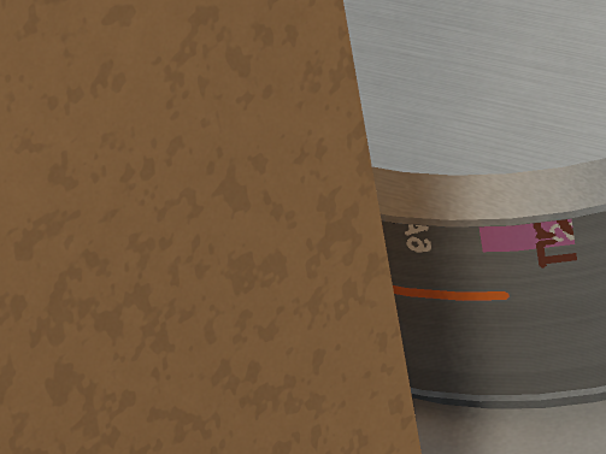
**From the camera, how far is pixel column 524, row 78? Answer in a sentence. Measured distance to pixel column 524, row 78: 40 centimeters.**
The distance from the camera to pixel column 524, row 78 is 40 centimeters.

